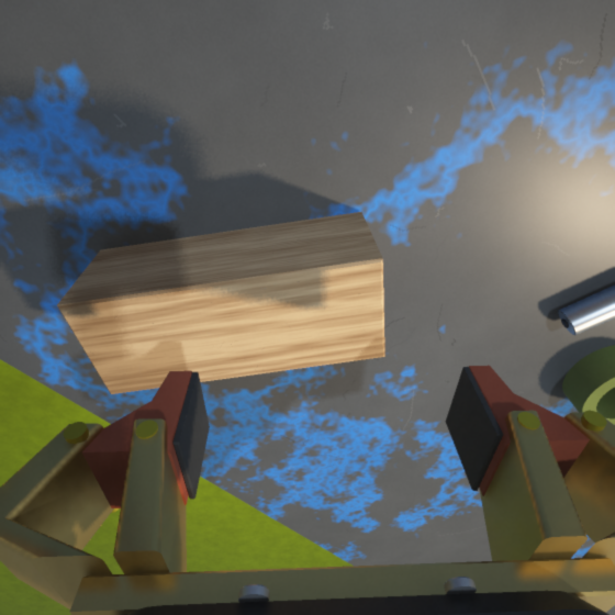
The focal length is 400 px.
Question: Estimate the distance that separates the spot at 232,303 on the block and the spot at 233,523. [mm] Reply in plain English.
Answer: Roughly 2316 millimeters in a straight line.

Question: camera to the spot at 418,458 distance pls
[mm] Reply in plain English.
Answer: Its depth is about 271 millimeters.

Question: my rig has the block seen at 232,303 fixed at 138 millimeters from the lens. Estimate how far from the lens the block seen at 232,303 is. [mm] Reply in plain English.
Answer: The camera is 138 millimeters from the block seen at 232,303.

